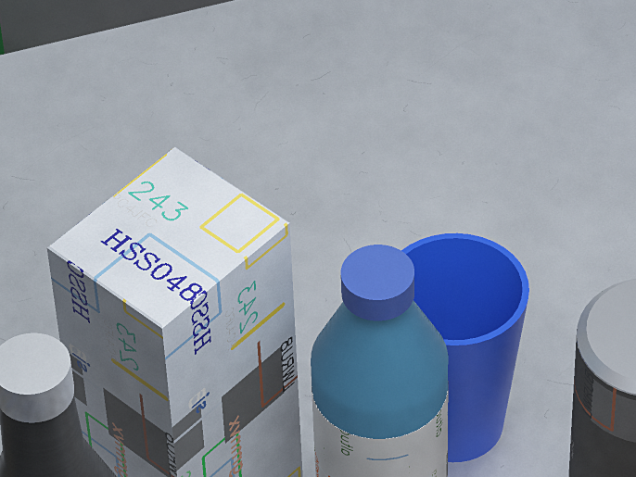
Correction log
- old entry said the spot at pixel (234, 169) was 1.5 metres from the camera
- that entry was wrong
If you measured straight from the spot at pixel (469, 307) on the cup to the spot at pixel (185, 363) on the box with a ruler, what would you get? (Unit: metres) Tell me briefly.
The distance is about 0.2 metres.
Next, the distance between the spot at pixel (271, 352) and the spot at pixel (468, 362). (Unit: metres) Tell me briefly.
approx 0.1 metres
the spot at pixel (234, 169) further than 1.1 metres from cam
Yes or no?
yes
